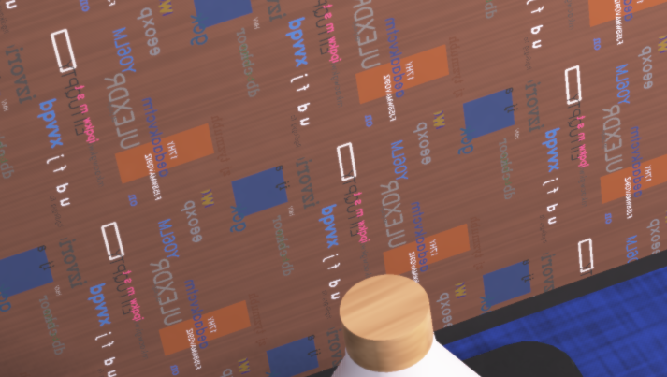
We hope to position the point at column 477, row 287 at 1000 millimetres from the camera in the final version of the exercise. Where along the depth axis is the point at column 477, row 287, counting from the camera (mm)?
about 1055 millimetres
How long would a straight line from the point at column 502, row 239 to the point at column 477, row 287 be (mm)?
about 27 millimetres
